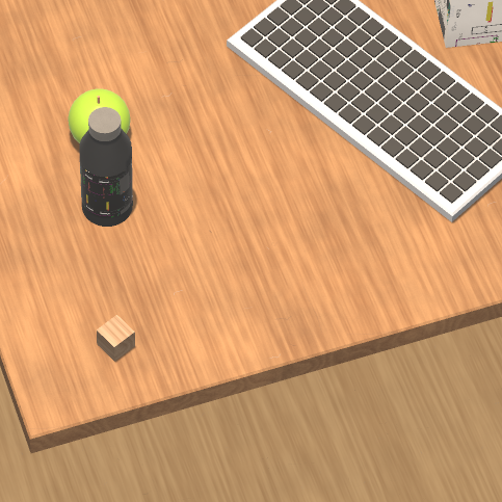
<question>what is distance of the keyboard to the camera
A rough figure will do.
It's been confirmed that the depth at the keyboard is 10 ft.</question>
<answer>10 ft.</answer>
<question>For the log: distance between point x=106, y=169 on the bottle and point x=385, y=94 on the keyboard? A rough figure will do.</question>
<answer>1 ft.</answer>
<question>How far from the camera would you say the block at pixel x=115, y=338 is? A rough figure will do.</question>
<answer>9 ft.</answer>
